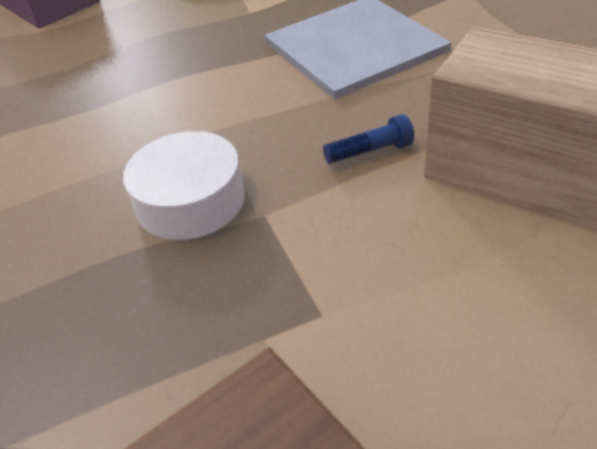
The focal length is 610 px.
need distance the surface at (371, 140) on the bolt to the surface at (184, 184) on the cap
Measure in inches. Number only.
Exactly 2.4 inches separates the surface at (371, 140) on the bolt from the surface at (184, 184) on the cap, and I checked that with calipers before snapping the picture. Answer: 2.4
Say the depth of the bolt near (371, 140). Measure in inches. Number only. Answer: 7.7
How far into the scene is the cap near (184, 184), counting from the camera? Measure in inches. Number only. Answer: 7
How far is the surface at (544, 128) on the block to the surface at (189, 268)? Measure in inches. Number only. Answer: 4
